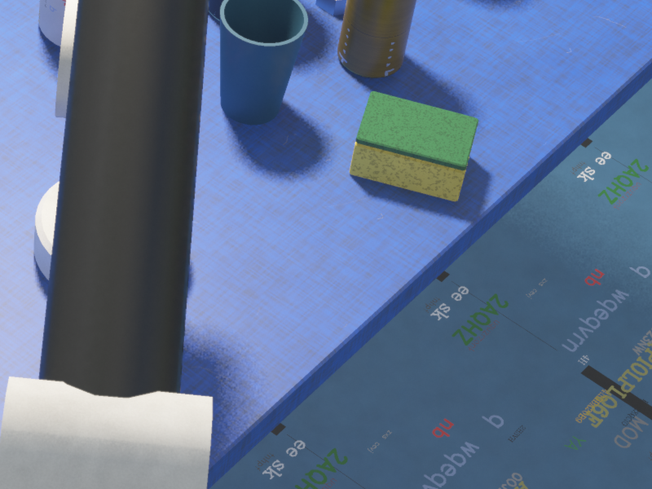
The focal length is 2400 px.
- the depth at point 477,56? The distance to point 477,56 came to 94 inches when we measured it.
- 94 inches
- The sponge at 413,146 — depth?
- approximately 87.2 inches
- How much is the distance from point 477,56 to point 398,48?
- approximately 4.2 inches
